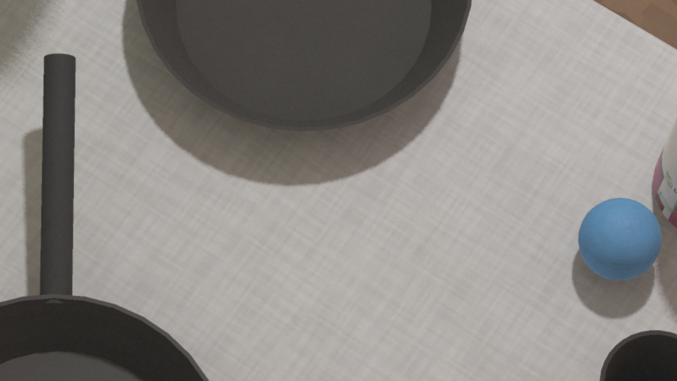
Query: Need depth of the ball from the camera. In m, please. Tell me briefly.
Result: Roughly 1.34 m.
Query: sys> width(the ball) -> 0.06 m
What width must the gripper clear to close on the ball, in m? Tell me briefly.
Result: 0.06 m
